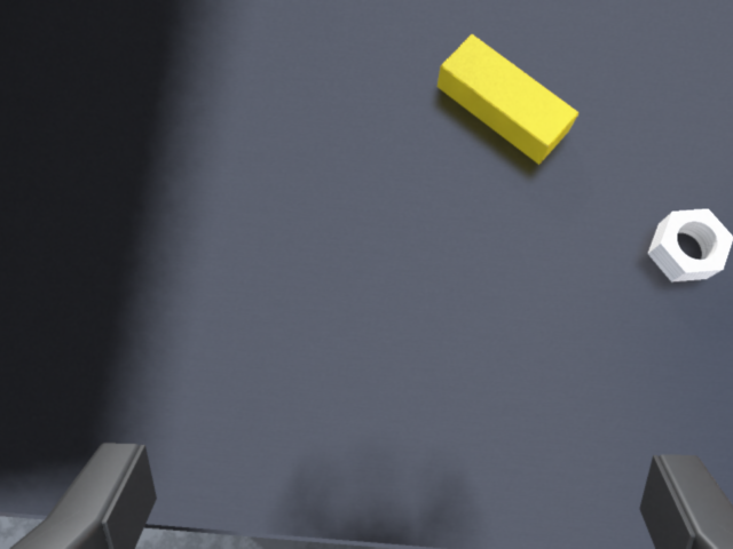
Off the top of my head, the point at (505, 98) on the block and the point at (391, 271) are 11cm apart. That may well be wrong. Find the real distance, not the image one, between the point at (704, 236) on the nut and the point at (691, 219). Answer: As the crow flies, the point at (704, 236) on the nut to the point at (691, 219) is 1.5cm.
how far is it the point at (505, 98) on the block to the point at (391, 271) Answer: Measured in 3D, the distance from the point at (505, 98) on the block to the point at (391, 271) is 10.9cm.
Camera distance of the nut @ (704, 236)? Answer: The z-distance from the camera to the nut @ (704, 236) is 33.4cm.
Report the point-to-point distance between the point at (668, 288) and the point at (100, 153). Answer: The Euclidean distance from the point at (668, 288) to the point at (100, 153) measures 30.7cm.
